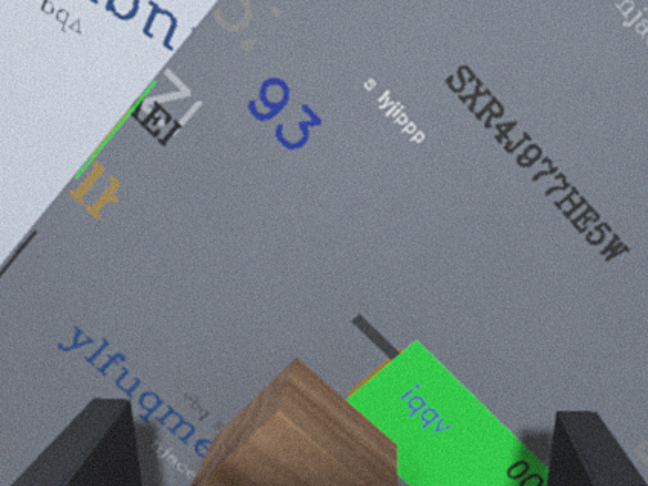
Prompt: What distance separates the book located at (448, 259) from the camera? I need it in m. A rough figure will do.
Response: 0.12 metres

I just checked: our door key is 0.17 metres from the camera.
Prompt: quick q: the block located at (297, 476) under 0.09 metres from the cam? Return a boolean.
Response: False

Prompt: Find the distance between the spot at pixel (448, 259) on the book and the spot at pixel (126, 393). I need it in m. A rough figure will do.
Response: 0.07 metres

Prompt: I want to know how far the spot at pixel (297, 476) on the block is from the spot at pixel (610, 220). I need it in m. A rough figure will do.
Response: 0.07 metres

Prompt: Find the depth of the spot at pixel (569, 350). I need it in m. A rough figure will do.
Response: 0.12 metres

